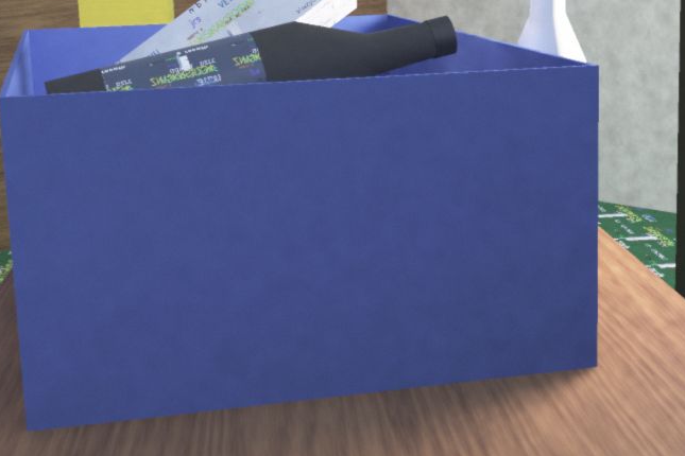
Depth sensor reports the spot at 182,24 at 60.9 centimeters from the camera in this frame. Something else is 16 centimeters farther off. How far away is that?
76.9 centimeters

